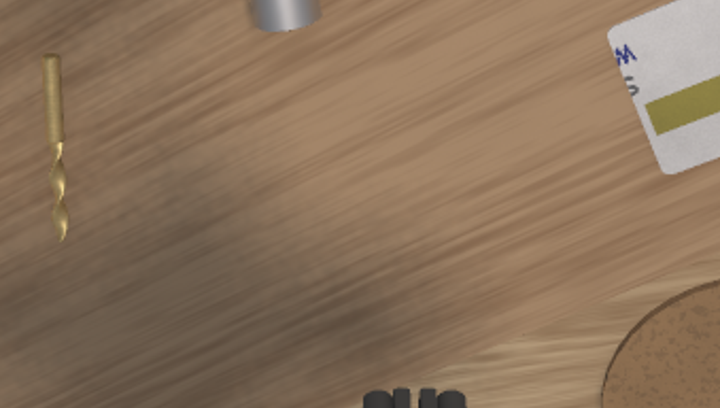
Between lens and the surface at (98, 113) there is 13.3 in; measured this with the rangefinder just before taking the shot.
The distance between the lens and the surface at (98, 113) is 13.3 in.
